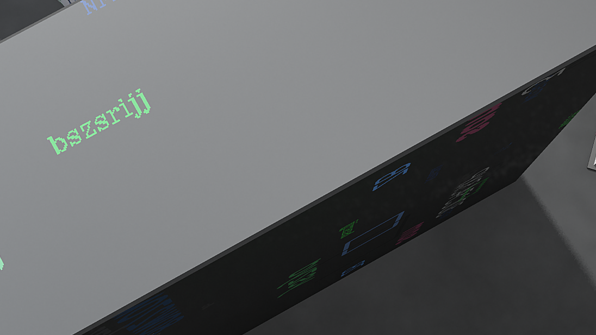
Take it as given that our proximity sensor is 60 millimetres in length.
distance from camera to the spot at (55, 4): 525 millimetres
